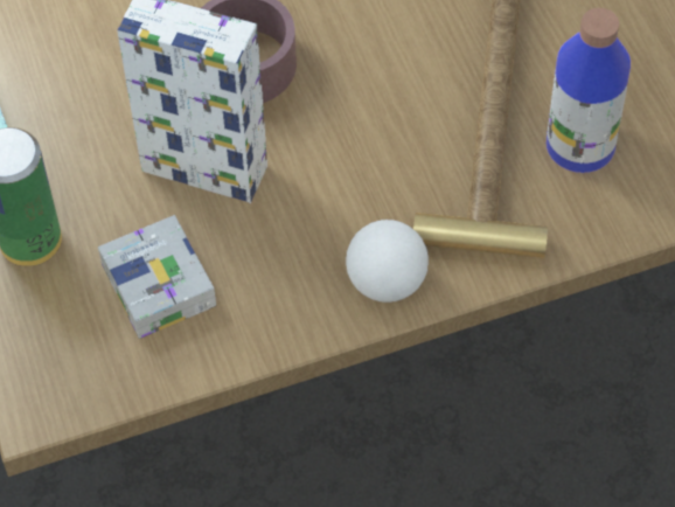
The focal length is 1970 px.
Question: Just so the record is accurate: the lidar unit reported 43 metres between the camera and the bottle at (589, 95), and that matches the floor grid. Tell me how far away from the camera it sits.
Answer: Roughly 1.59 metres. The 43 metres figure must have the wrong number or unit.

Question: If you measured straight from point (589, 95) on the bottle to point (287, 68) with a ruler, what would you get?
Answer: I get 0.28 metres.

